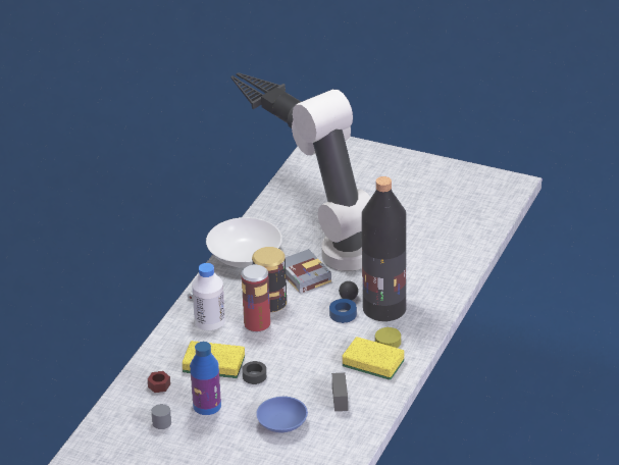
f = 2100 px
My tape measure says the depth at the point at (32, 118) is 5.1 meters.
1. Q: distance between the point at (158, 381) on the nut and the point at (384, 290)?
I get 0.4 meters.
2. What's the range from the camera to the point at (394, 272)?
Depth: 3.42 meters.
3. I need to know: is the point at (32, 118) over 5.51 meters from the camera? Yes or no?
no
